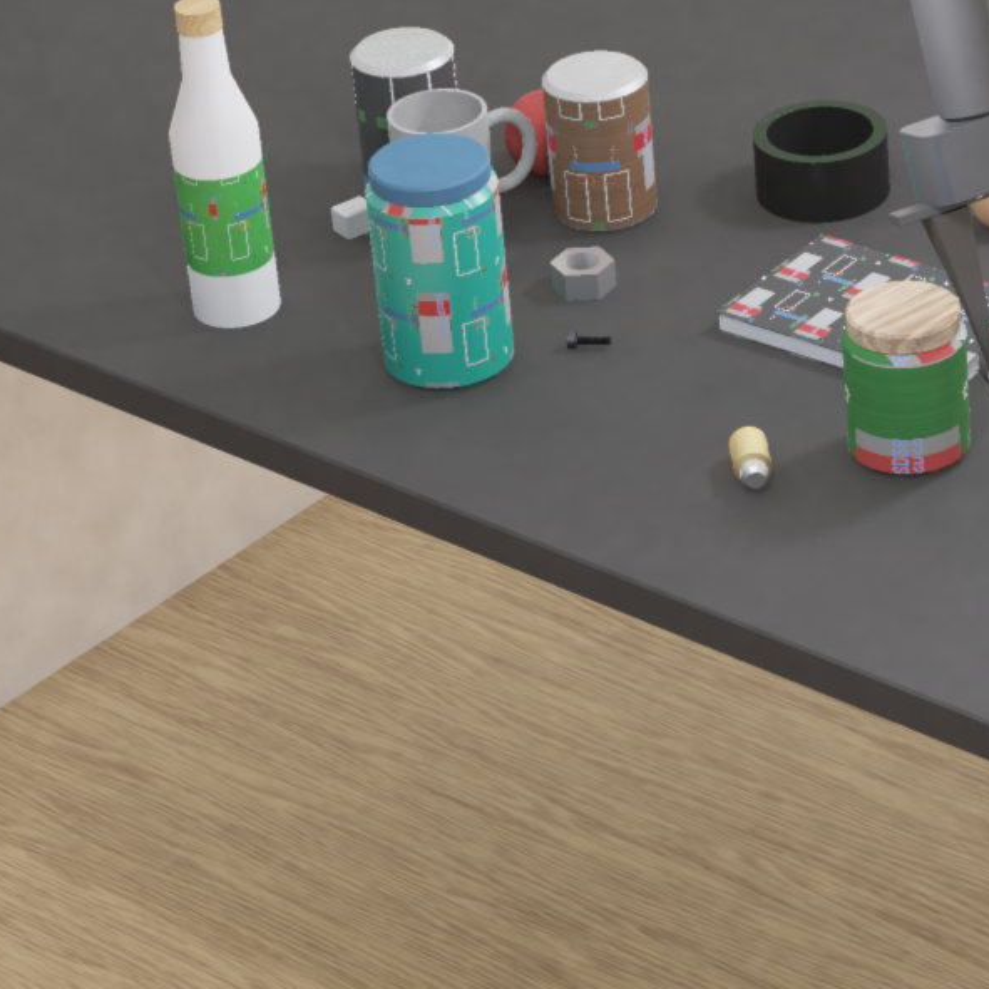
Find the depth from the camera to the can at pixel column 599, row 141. 308 cm.
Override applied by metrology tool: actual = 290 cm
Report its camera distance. 290 cm.
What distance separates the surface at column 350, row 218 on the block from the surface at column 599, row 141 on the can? 18 cm.
